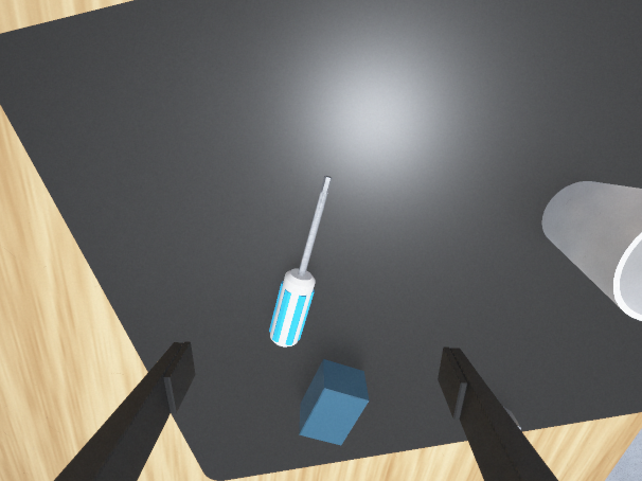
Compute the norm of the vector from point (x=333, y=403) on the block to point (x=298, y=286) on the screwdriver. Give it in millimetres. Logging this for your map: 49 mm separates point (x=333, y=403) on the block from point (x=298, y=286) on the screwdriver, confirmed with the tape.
49

